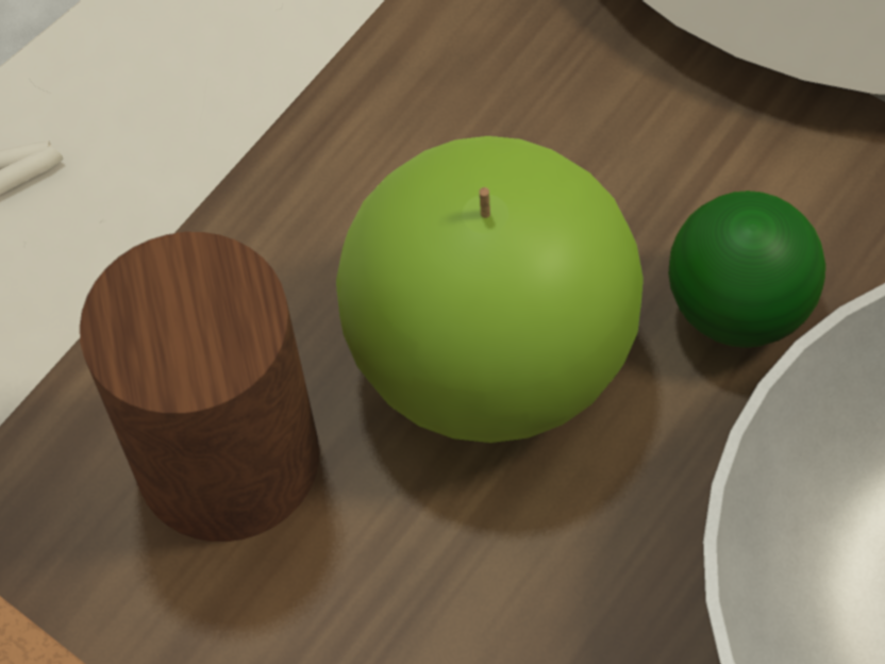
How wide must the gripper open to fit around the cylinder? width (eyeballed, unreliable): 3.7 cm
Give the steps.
Depth ≈ 50.9 cm
Edge pixels: (110, 418), (297, 355)
Size in the image = √((297 - 110)² + (418 - 355)²) = 197 px
Focal length ≈ 2080 px
Real size = depth × size in the image / focal length = 50.9 × 197 / 2080 = 4.8 cm
